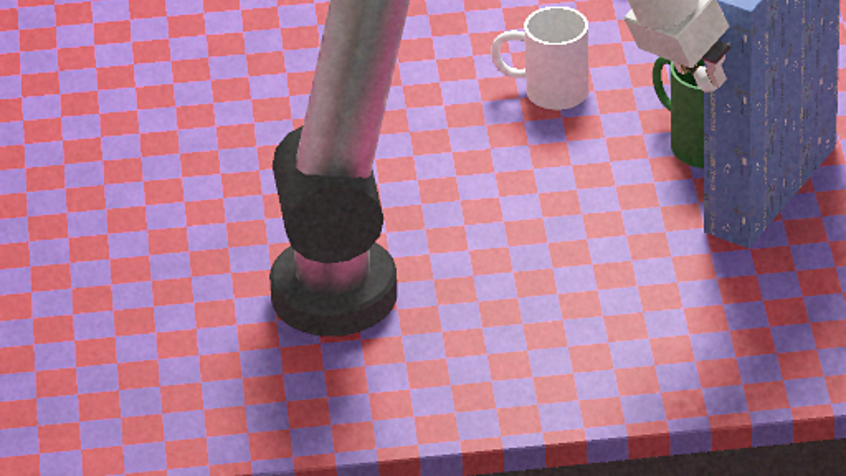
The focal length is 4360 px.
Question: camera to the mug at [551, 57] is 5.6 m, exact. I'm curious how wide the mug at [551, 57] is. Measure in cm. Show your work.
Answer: Depth: about 560.0 cm (from the question)
Edges: (493, 59), (587, 57)
Apparent span = sqrt((587 - 493)^2 + (59 - 57)^2) = 94 px
Real span = depth * apparent span / focal length = 560.0 * 94 / 4360 = 12.1 cm
